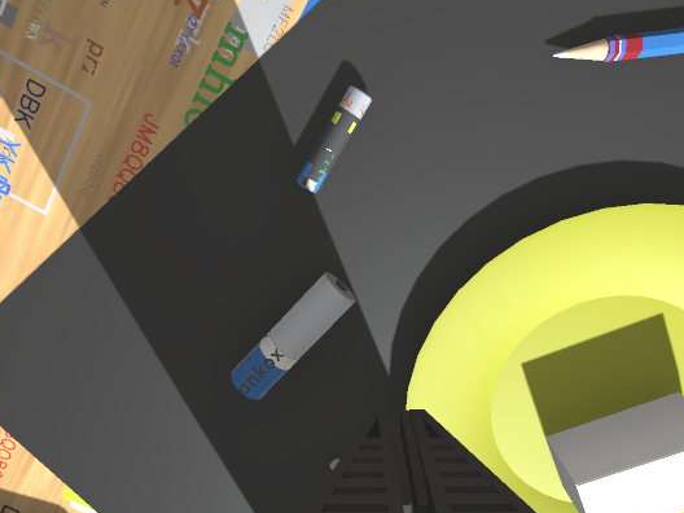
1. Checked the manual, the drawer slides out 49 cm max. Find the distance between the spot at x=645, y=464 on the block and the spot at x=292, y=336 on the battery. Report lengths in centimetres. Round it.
Measured point to point, the spot at x=645, y=464 on the block and the spot at x=292, y=336 on the battery are 15 cm apart.
